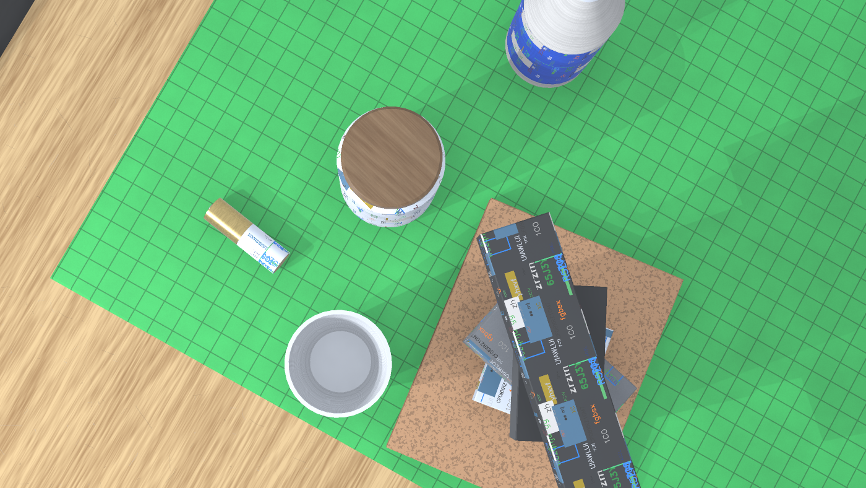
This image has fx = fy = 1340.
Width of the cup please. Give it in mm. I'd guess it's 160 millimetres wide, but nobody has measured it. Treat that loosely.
~77 mm
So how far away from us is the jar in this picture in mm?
~936 mm
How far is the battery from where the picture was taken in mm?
~1042 mm
